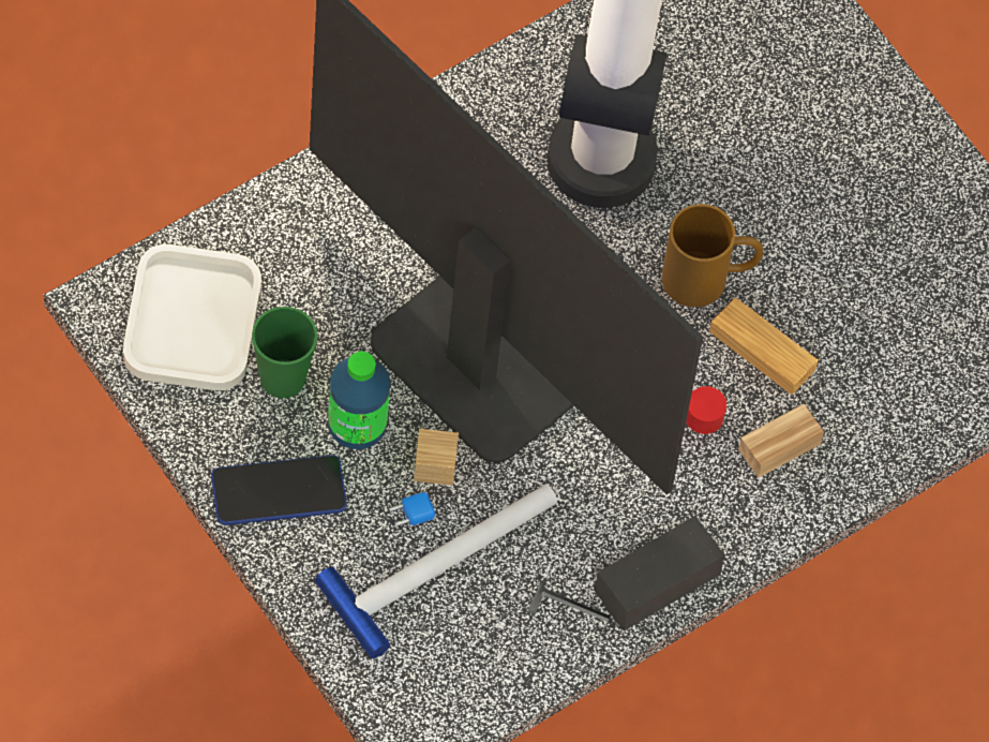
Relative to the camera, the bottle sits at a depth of 5.45 m.
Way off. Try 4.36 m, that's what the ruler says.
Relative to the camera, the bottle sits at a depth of 4.36 m.
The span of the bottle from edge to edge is 0.05 m.
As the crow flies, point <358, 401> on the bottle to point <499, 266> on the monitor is 0.19 m.
